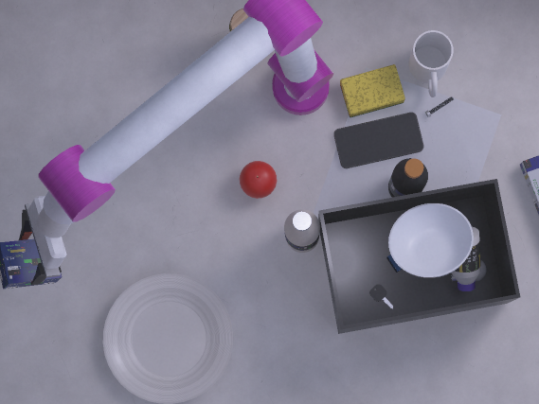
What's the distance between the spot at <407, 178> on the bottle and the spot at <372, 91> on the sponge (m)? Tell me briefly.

~0.25 meters

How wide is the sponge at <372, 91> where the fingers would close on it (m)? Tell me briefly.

The sponge at <372, 91>: about 0.07 meters.

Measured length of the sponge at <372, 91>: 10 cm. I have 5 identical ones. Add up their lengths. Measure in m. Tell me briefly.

That comes to 0.5 meters.

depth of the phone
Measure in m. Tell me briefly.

It's 2.6 meters away.

